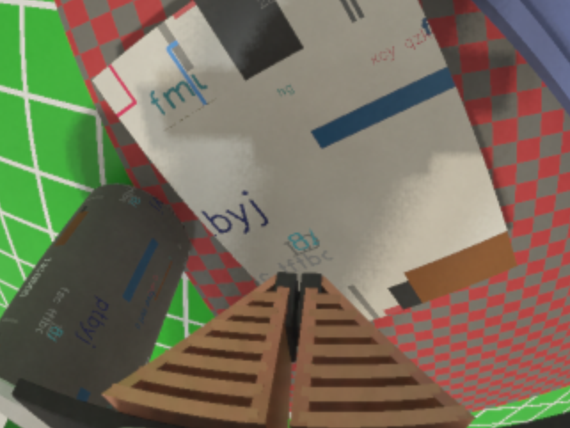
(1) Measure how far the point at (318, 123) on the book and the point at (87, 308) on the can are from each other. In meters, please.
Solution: 0.11 metres
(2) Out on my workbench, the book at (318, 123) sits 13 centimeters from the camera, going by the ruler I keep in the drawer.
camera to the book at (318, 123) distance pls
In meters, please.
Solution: 0.13 metres
